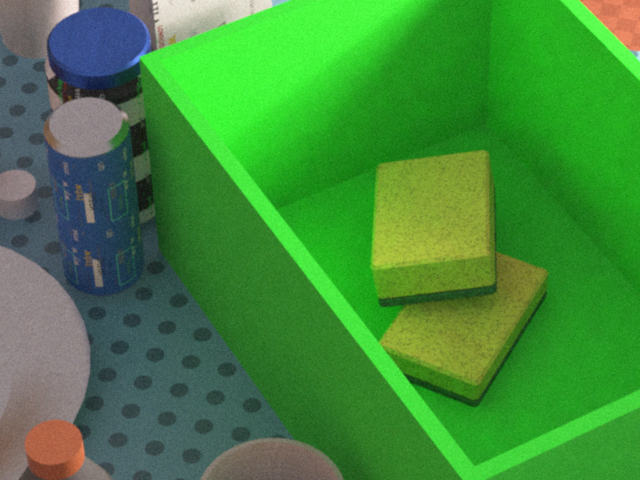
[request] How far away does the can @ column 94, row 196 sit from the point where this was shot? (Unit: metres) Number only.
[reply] 1.4
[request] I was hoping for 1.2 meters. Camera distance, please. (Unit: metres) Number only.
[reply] 1.4
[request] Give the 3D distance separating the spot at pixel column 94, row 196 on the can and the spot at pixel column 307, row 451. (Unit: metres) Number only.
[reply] 0.23
